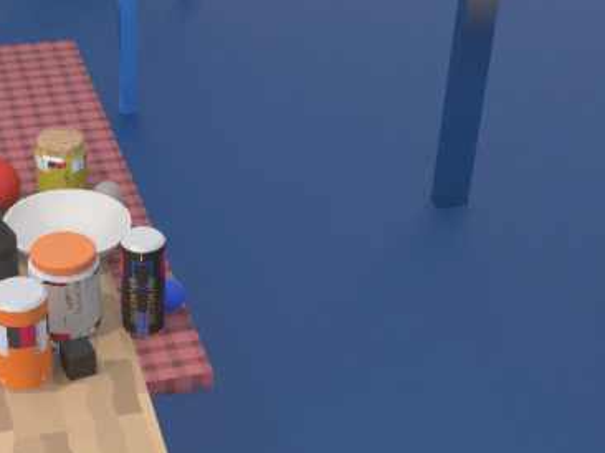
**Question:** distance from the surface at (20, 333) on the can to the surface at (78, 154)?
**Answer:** about 0.41 meters

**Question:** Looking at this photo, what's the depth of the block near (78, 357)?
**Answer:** about 1.52 meters

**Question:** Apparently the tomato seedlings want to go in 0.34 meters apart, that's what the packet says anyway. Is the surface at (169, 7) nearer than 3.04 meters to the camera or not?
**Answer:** no

